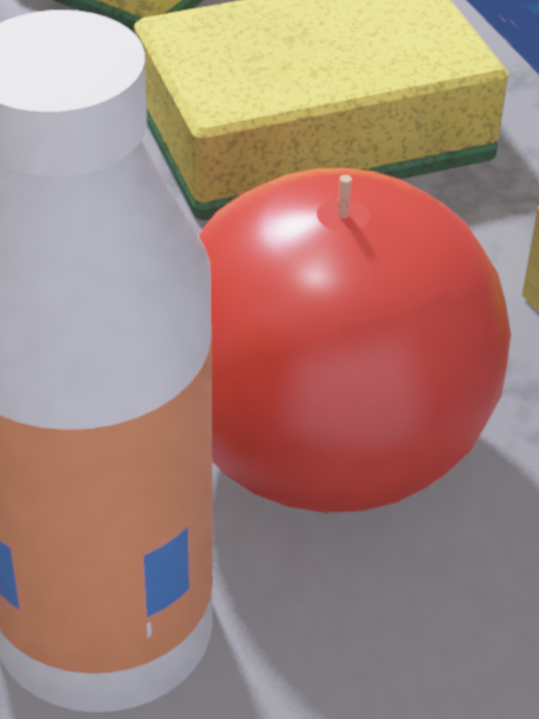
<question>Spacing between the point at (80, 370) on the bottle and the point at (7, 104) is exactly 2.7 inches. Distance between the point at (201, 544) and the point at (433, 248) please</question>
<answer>~4.6 inches</answer>
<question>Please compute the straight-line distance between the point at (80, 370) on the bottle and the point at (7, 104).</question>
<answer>2.7 inches</answer>
